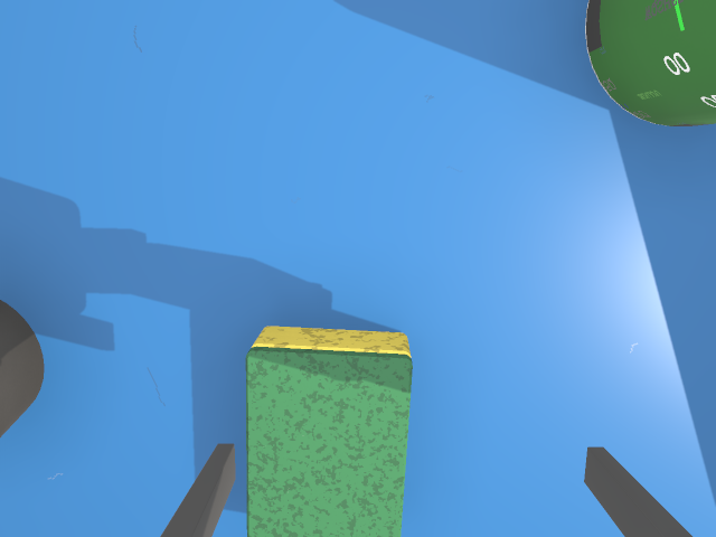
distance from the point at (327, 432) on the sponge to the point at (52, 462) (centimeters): 13.6
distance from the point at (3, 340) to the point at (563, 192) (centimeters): 22.3
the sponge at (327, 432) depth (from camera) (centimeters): 18.4
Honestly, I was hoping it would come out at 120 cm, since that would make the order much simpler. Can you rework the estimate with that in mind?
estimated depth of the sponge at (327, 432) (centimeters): 18.4
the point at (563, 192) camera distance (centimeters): 19.2
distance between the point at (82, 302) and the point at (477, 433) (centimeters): 17.6
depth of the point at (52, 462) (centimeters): 22.5
